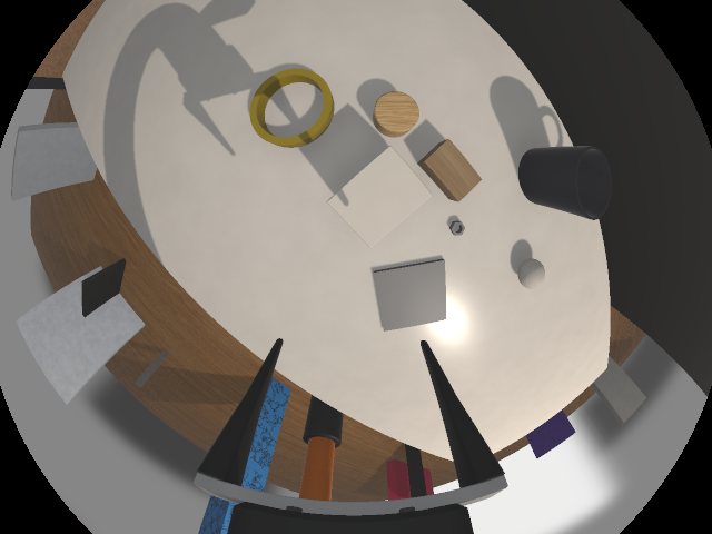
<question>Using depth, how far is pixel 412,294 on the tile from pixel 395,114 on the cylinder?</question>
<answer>215 millimetres</answer>
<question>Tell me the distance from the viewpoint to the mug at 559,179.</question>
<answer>165 millimetres</answer>
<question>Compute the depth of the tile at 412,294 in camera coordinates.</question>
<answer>295 millimetres</answer>
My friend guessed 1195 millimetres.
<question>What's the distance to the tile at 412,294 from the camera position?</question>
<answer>295 millimetres</answer>
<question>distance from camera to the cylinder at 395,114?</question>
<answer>194 millimetres</answer>
